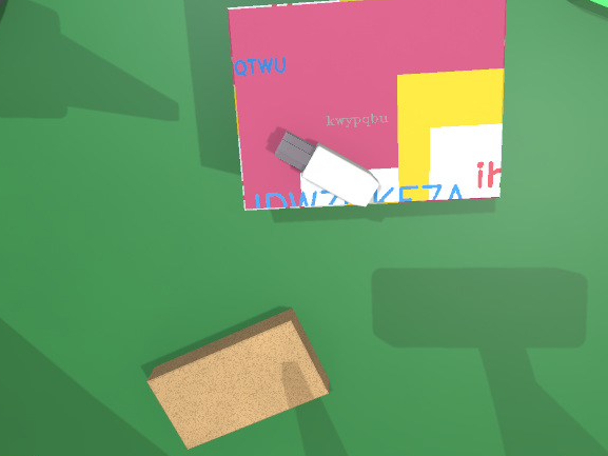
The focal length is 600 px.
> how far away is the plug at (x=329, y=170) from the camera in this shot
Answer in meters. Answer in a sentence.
It's 0.264 m away.
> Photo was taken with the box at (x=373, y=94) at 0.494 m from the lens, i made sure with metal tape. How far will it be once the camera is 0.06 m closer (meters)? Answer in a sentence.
Going by the figure you gave, it's 0.434 m.
